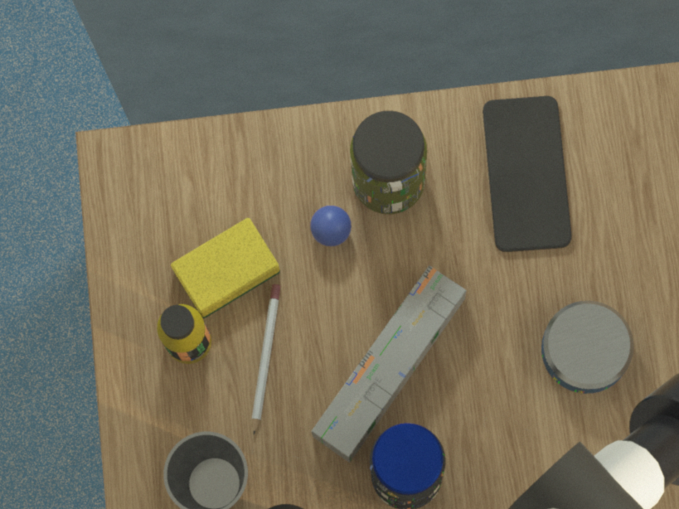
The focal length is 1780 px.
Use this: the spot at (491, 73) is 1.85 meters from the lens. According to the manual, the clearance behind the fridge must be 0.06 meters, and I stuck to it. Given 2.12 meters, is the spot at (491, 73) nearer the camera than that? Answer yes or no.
yes
